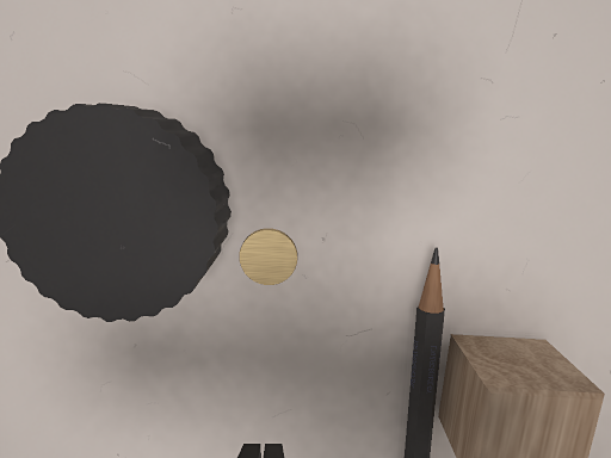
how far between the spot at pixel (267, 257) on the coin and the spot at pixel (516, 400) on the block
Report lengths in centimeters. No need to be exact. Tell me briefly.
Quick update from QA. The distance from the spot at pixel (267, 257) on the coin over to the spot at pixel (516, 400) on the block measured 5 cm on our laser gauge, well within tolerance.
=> 5 cm
